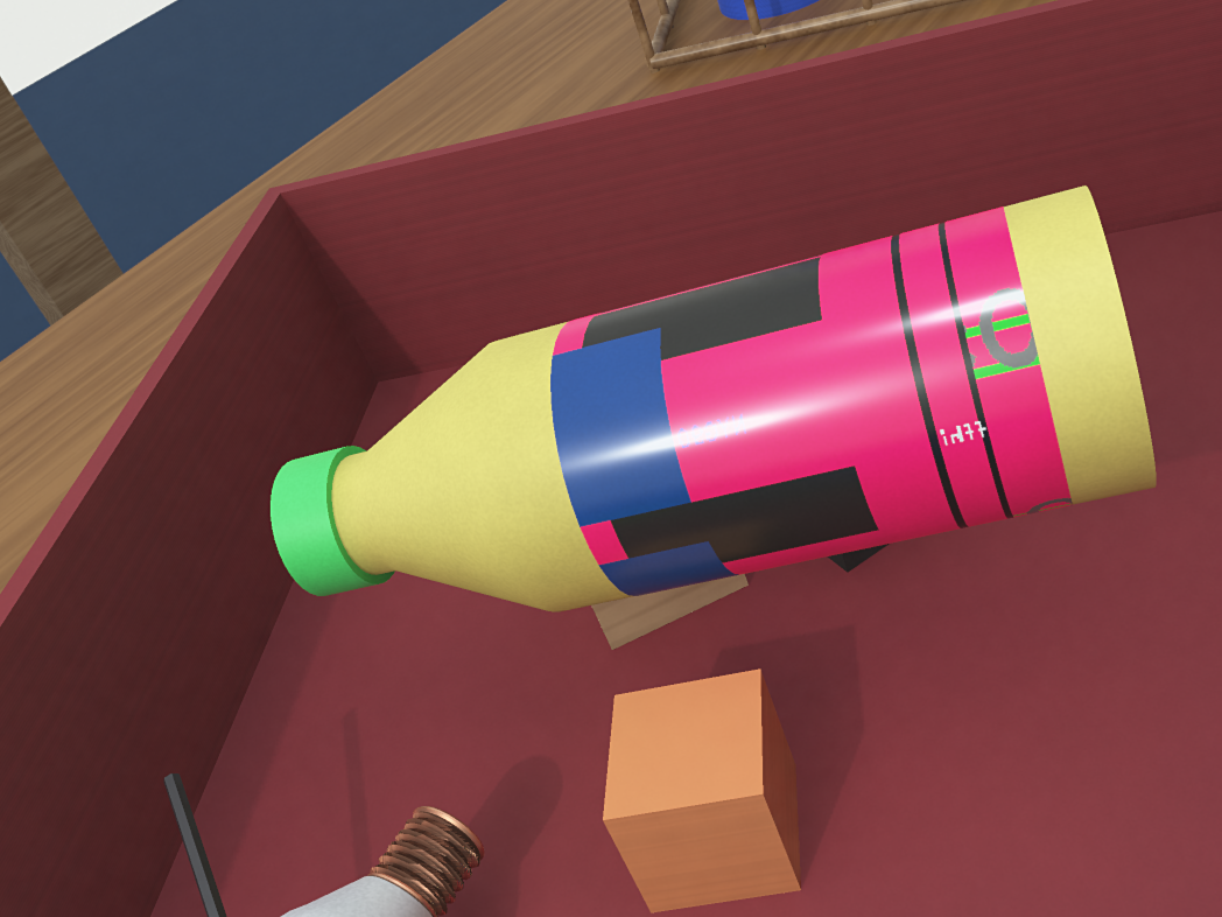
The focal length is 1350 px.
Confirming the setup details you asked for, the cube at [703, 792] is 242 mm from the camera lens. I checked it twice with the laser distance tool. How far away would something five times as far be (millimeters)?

1210 mm.

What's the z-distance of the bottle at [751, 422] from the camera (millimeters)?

Roughly 237 mm.

